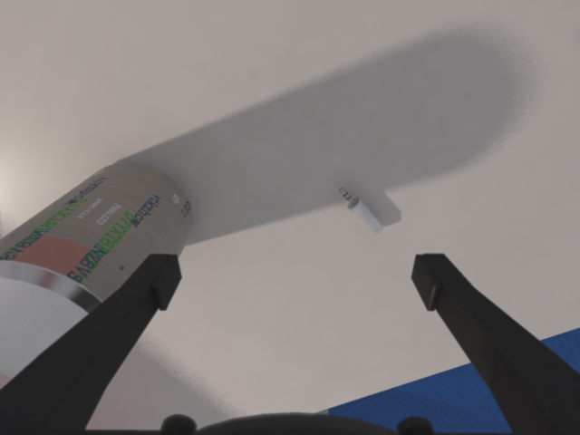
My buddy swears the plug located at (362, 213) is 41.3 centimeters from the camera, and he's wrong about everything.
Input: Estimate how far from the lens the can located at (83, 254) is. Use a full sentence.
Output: The can located at (83, 254) has a depth from the camera of 13.1 centimeters.
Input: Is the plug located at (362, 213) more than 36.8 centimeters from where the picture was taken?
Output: No
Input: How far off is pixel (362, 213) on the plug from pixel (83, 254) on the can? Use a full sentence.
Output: The direct distance between pixel (83, 254) on the can and pixel (362, 213) on the plug works out to 15.6 centimeters.
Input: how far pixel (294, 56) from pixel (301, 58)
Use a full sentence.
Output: Pixel (294, 56) and pixel (301, 58) are 0.4 centimeters apart.
